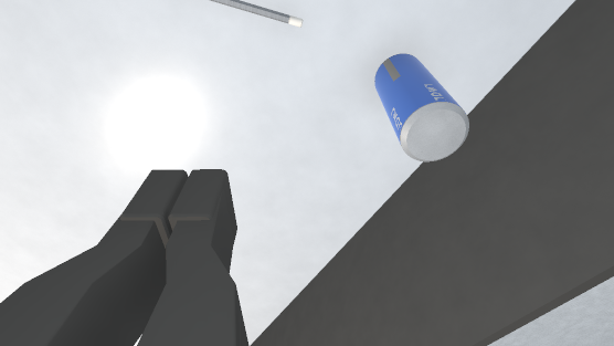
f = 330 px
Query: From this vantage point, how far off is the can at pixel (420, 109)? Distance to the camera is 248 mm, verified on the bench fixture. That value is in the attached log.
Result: 248 mm
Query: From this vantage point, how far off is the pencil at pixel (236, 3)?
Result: 319 mm
